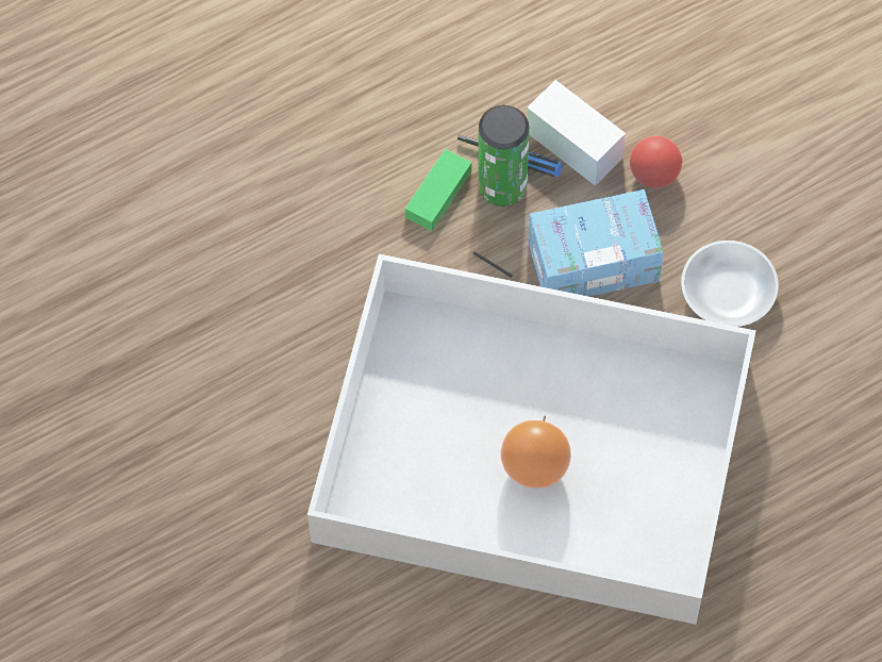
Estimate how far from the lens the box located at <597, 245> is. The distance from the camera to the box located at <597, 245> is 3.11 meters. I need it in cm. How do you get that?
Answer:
Distance ≈ 311.0 cm, as given
There's nothing to calculate: the depth is 311.0 cm.
